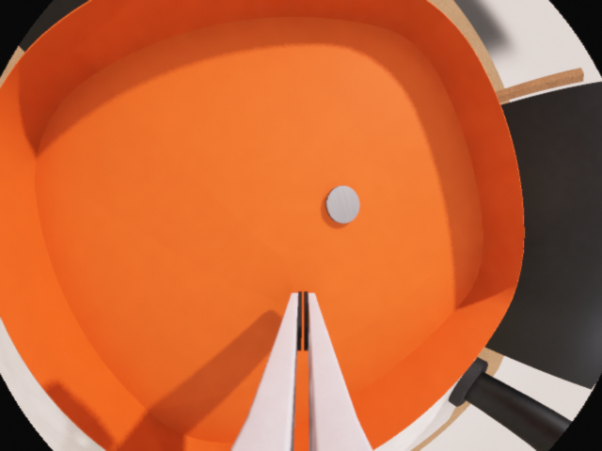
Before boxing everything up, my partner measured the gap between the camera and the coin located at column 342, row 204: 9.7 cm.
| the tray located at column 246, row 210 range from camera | 8.6 cm |
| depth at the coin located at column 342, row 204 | 9.7 cm |
